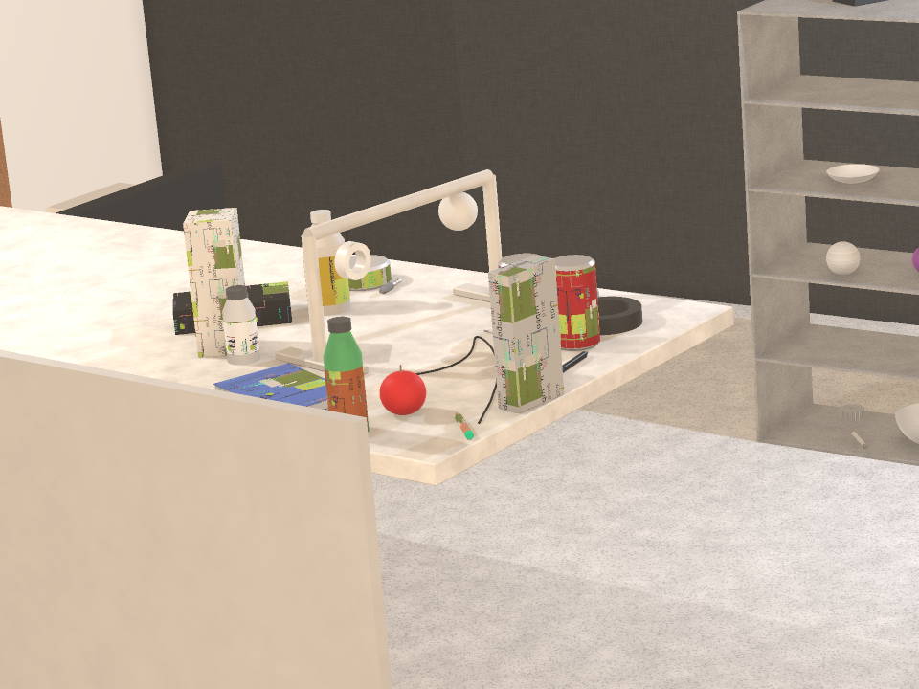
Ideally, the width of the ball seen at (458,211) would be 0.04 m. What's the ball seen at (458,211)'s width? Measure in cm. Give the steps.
Depth ~ 376.3 cm
Endpoints: (441, 218), (476, 205)
Apparent span = sqrt((476 - 441)**2 + (218 - 205)**2) = 37 px
Focal length ~ 2610 px
Physical span = depth * apparent span / focal length = 376.3 * 37 / 2610 = 5.3 cm
